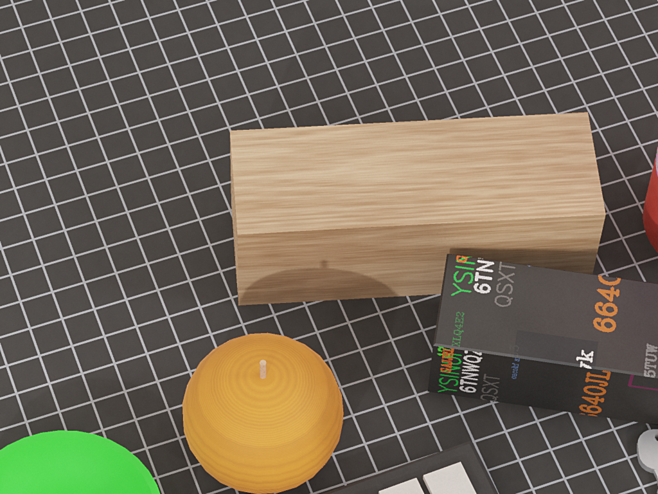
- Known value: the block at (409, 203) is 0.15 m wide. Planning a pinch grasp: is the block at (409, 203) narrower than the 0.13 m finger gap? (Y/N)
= N
